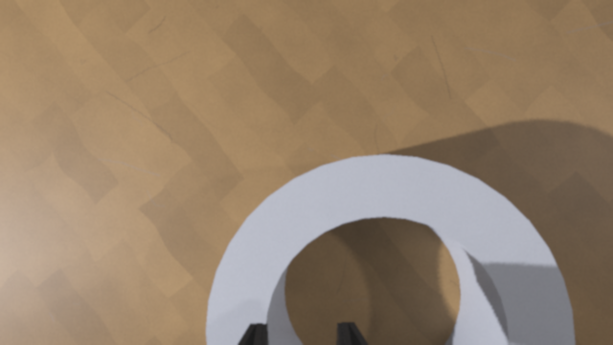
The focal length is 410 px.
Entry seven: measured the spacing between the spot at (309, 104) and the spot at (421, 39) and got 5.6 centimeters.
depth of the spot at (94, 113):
18.6 centimeters
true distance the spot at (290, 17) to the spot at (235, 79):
3.7 centimeters
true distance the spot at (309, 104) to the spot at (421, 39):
5.6 centimeters
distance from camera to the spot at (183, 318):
18.3 centimeters
